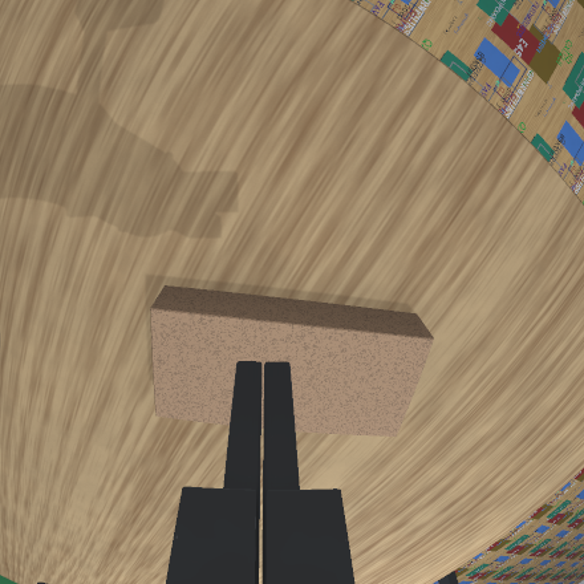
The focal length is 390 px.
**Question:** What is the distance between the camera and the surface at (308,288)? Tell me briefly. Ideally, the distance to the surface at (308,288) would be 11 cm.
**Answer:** 29.8 cm.

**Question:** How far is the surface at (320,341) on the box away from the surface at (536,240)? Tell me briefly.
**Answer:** Somewhere around 21.1 cm.

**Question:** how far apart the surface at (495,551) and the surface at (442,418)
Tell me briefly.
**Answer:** Roughly 220.3 cm in a straight line.

